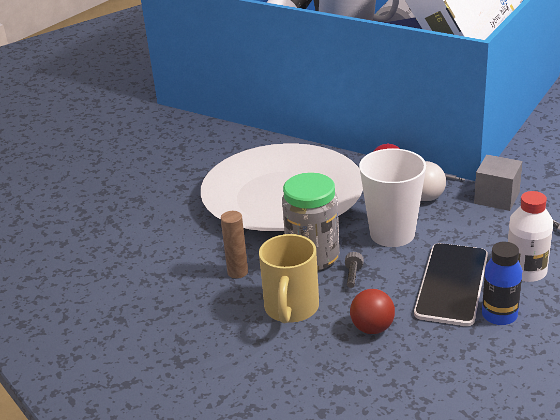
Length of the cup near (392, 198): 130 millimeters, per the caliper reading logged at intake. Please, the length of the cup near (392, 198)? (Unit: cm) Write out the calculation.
Physical size ≈ 13.0 cm (as stated)
No estimate is needed, so the answer is 13.0 cm.
